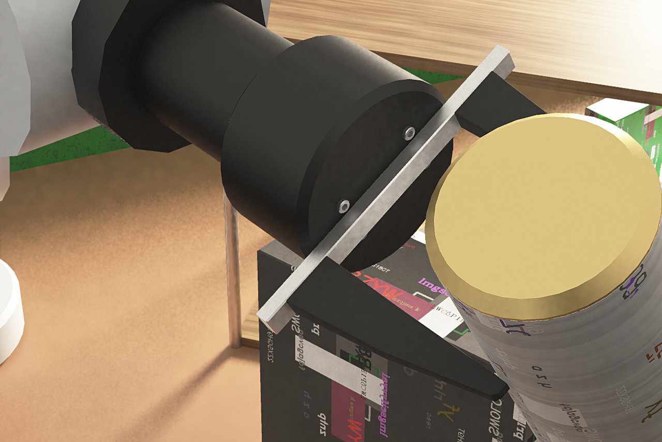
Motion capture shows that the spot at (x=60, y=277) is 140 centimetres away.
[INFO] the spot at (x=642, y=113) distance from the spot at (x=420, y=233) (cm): 28
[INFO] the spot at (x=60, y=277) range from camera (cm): 140
